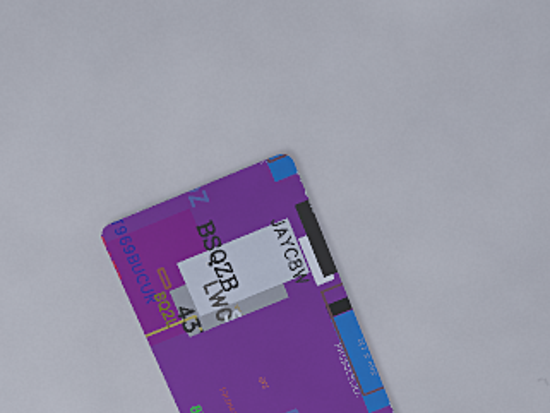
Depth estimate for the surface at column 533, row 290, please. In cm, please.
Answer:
Approx. 19.5 cm
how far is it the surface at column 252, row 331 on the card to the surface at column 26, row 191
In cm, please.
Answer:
Approx. 7 cm
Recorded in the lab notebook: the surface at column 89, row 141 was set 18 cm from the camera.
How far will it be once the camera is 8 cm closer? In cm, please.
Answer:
10 cm
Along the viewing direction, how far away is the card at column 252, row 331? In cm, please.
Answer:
Approx. 18.8 cm
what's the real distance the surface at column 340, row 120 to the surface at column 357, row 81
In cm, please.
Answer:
Approx. 1.1 cm
